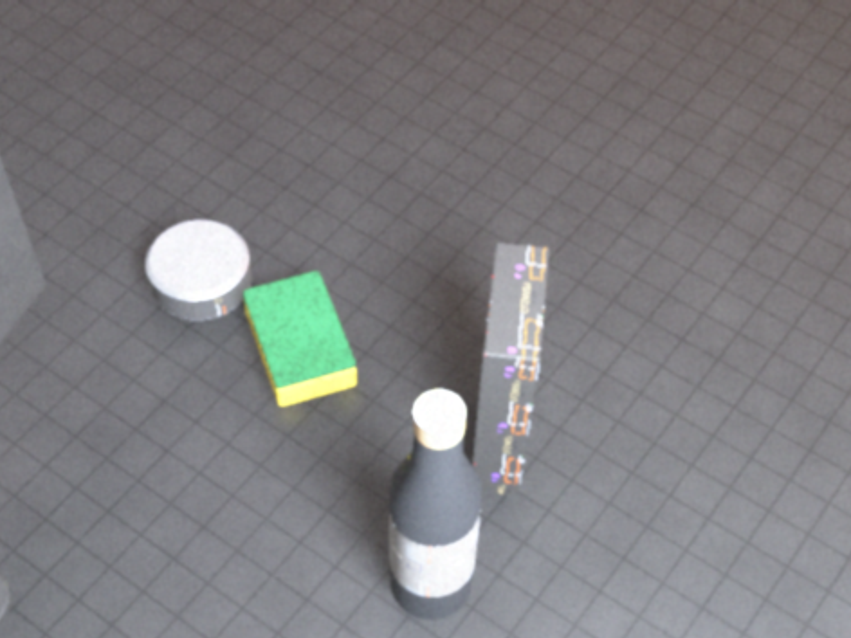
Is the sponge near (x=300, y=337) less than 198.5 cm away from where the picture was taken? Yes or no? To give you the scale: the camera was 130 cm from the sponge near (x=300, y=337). yes
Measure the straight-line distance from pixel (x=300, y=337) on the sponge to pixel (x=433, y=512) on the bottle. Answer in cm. 34.2
